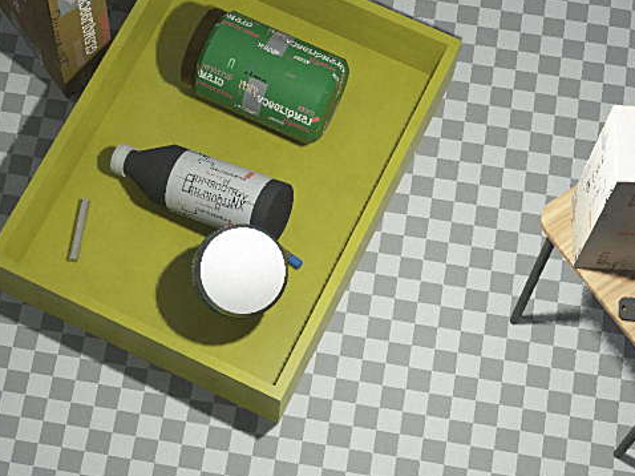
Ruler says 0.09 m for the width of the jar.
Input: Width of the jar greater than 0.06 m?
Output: yes
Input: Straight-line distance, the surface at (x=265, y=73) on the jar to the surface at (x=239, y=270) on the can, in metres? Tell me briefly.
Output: Straight line: 0.21 m.
